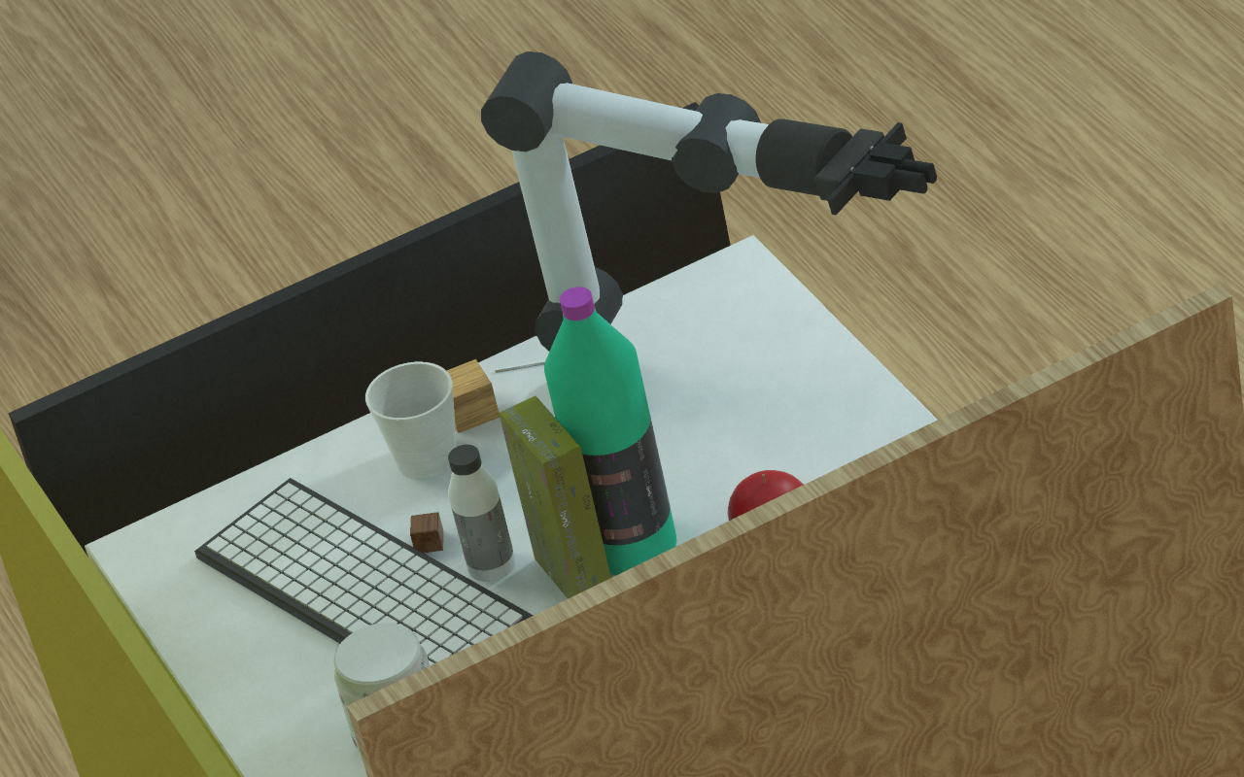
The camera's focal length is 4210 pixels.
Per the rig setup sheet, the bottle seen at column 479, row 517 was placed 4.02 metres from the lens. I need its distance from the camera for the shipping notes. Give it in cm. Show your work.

Distance from the camera = 402.0 cm (as stated)
There's nothing to calculate: the depth is 402.0 cm.
